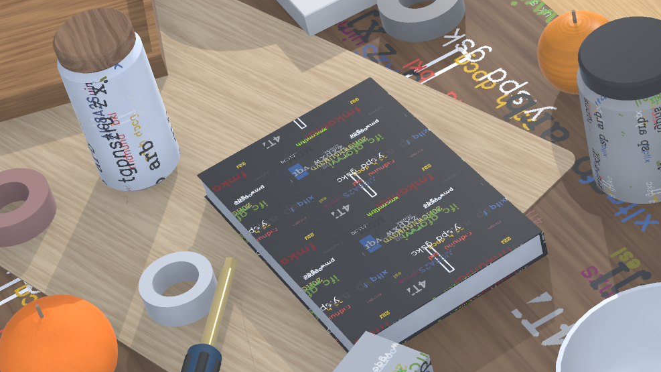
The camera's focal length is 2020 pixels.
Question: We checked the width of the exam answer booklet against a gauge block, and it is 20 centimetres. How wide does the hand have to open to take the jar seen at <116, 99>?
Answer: 6 centimetres.

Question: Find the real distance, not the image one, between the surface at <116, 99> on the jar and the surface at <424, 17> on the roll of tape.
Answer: 25 centimetres.

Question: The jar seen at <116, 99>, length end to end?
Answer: 13 centimetres.

